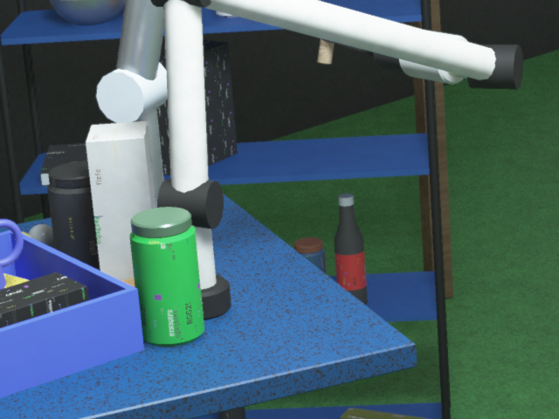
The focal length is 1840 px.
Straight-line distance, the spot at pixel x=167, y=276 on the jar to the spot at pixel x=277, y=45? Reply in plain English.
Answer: Around 12.9 feet.
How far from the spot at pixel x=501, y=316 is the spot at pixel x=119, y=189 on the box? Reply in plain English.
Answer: 7.7 feet or so.
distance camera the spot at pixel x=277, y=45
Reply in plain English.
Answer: Maybe 19.6 feet.
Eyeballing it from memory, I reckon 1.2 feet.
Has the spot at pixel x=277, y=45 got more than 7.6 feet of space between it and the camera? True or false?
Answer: true
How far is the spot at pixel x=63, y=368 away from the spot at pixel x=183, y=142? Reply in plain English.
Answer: Roughly 1 foot.
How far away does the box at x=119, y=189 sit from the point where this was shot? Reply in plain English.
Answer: Somewhere near 7.4 feet.
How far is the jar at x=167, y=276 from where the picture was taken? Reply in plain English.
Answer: Close to 6.8 feet.
